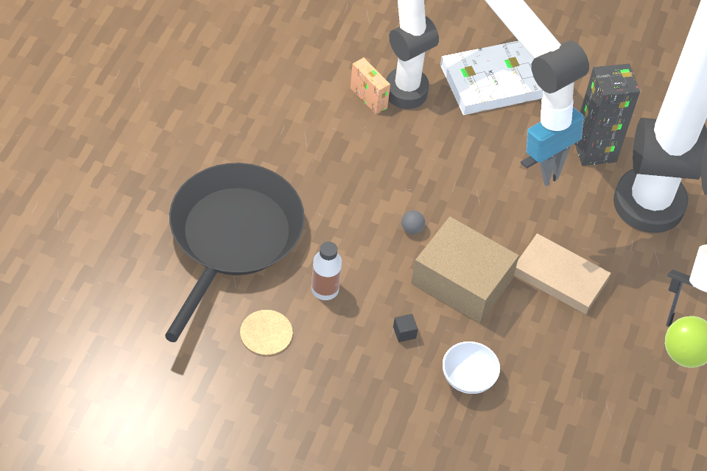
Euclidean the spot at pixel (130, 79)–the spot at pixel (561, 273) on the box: 0.9m
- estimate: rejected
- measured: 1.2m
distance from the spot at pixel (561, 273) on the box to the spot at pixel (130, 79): 1.2m
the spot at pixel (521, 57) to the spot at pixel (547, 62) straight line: 0.76m
